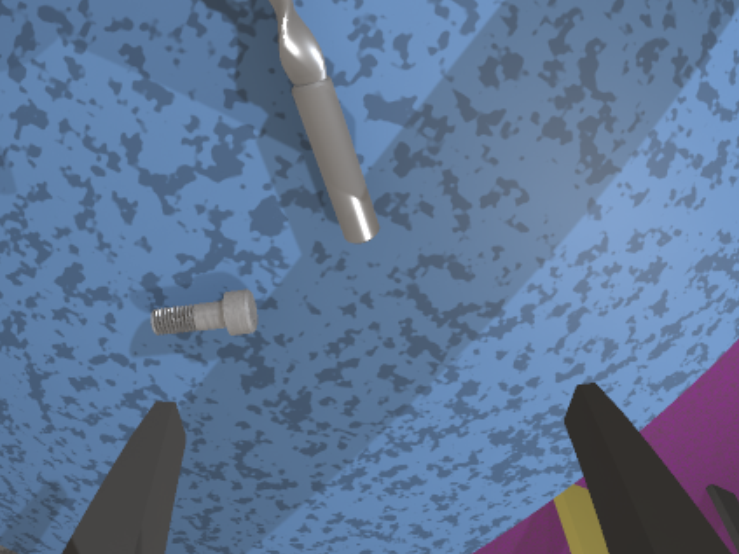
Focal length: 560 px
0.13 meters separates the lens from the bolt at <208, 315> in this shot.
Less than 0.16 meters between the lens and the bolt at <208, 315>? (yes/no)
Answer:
yes
